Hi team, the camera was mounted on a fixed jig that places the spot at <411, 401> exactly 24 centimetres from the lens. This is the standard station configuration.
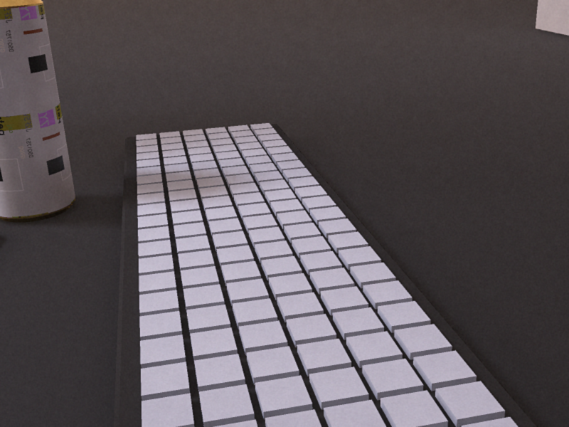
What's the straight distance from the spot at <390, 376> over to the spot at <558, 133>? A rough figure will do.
I get 45 centimetres.
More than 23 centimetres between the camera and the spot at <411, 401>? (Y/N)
Y
